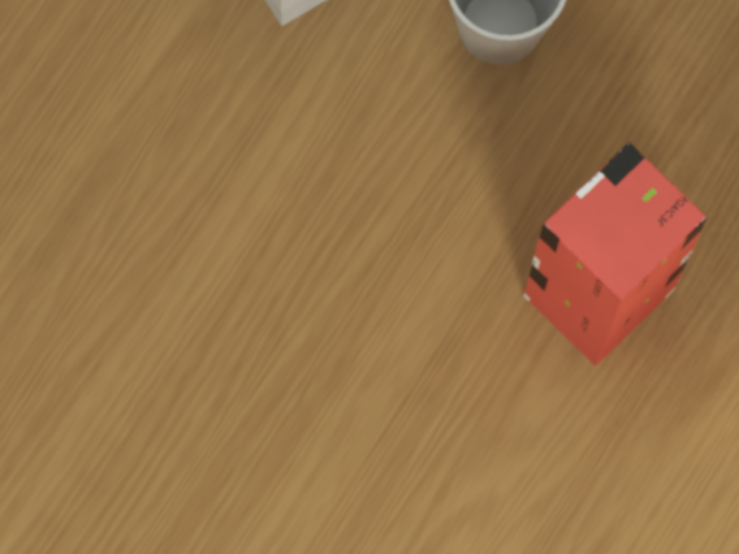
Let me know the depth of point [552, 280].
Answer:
roughly 1.94 metres
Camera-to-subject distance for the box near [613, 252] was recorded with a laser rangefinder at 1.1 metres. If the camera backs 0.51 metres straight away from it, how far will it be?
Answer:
1.61 metres
